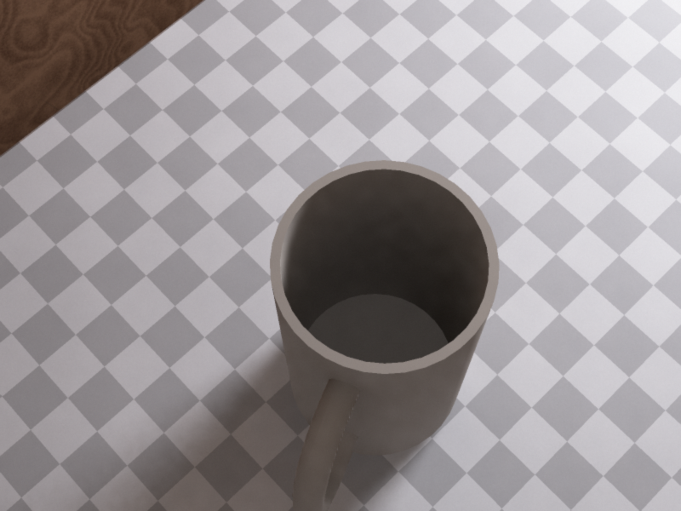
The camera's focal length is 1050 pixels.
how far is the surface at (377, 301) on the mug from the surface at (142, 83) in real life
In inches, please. 5.7 inches
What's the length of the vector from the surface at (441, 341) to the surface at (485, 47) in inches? 5.5 inches
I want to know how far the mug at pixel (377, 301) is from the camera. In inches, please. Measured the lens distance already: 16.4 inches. 16.4 inches
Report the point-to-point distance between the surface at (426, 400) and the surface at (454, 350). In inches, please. 1.7 inches
